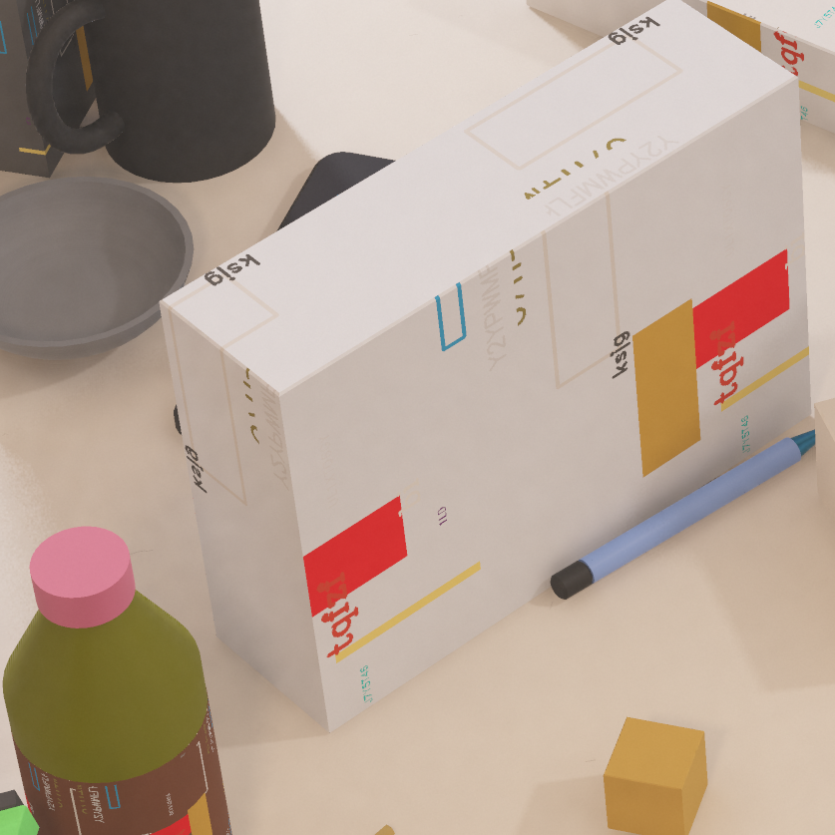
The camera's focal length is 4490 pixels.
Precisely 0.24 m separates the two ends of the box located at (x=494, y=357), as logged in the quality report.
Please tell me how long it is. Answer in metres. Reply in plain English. That's given as 0.24 m.
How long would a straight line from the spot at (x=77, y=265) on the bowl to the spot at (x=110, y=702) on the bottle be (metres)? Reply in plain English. I get 0.37 m.
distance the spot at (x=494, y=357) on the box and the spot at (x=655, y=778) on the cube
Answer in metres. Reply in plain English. 0.15 m
